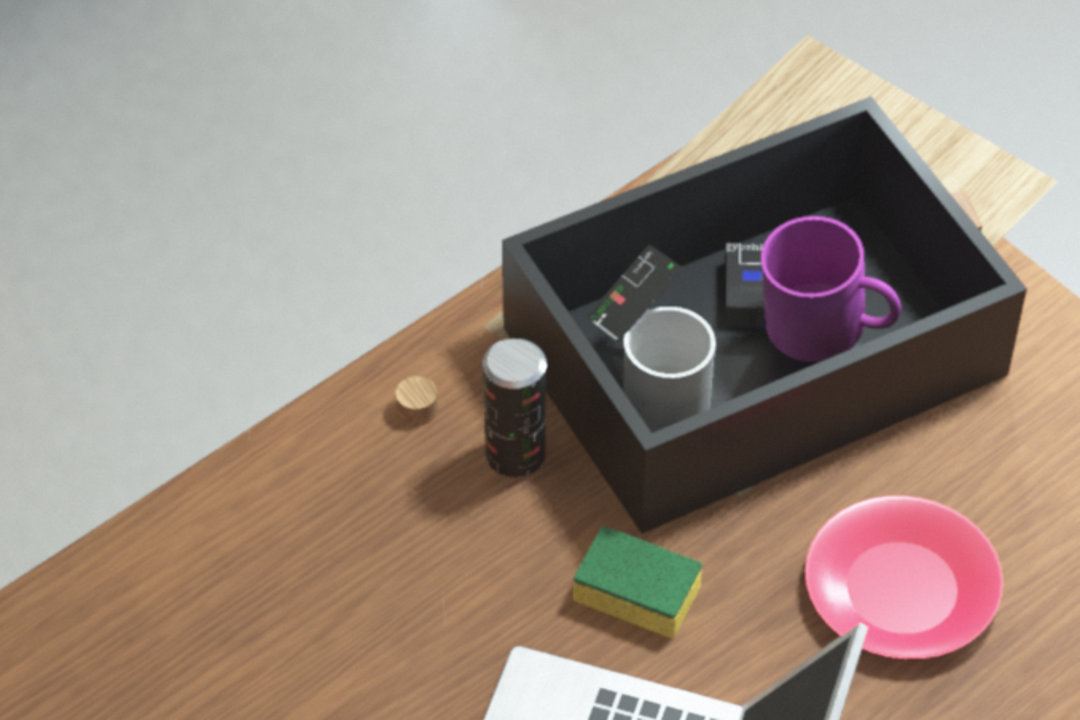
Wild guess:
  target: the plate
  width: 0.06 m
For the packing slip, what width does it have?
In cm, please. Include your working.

Depth ~ 238.7 cm
Endpoints: (806, 576), (1001, 576)
Apparent size = 1001 - 806 = 195 px
Focal length ~ 2800 px
Physical size = depth * apparent size / focal length = 238.7 * 195 / 2800 = 16.6 cm
